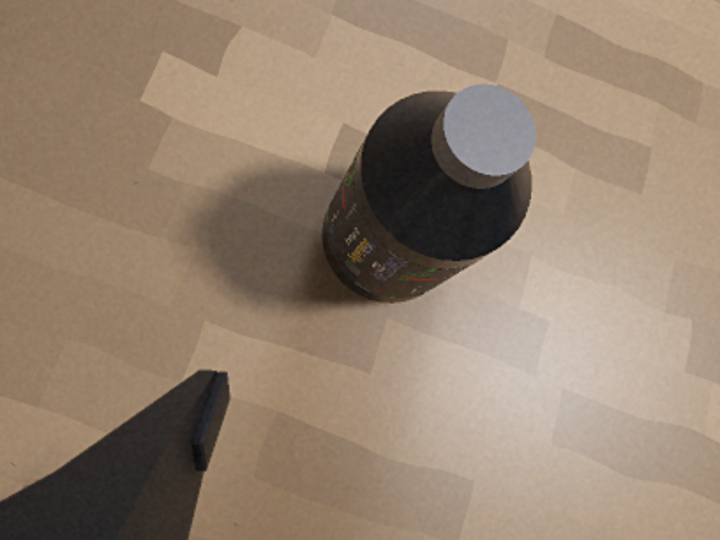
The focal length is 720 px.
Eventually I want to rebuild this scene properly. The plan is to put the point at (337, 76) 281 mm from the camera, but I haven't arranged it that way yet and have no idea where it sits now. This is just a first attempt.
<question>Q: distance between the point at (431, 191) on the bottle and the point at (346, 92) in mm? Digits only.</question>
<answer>144</answer>
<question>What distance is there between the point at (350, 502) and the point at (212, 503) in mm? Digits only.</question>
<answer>58</answer>
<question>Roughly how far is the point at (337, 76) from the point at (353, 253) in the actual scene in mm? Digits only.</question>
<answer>112</answer>
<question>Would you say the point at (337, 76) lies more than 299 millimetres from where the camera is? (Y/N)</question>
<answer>Y</answer>
